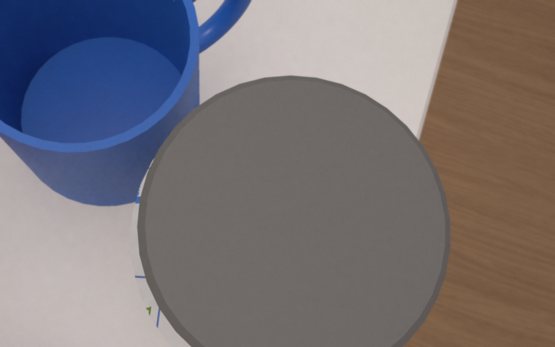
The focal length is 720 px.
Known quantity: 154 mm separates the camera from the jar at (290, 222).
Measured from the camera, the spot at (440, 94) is 1028 mm away.
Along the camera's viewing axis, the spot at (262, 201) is 154 mm out.
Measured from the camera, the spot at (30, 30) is 259 mm away.
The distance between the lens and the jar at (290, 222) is 154 mm.
